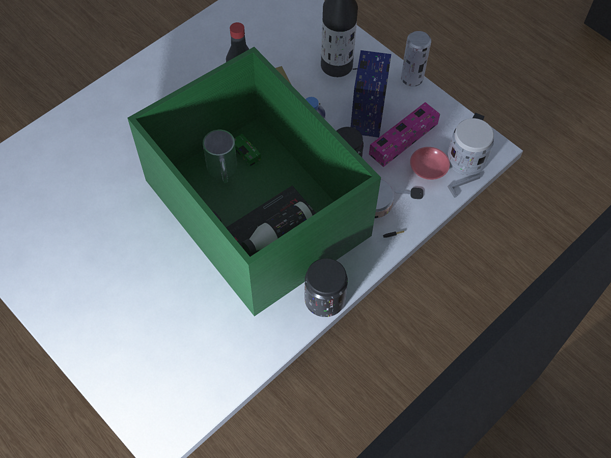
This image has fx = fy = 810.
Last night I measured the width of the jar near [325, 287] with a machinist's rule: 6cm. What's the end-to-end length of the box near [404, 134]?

14cm

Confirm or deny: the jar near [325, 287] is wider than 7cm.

no

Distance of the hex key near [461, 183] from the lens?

132cm

